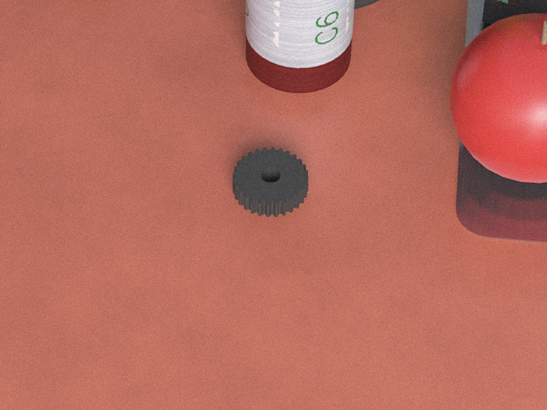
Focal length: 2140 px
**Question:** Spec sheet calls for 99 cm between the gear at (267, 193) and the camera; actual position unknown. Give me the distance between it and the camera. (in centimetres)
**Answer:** 82.1 cm

